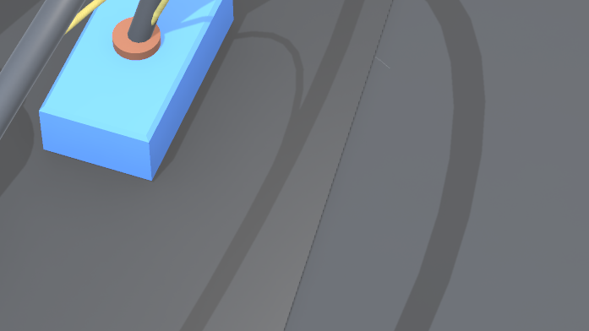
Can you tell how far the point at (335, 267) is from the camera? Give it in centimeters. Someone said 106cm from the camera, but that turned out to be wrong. 131cm
